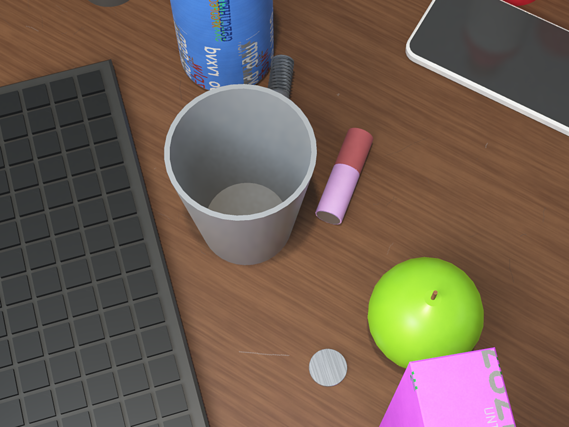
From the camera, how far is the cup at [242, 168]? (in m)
0.637
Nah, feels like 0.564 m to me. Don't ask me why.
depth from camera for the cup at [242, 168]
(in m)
0.637
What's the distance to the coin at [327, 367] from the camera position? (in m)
0.605
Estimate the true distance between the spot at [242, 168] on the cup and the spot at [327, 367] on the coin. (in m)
0.14
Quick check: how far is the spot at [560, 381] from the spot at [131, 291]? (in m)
0.272
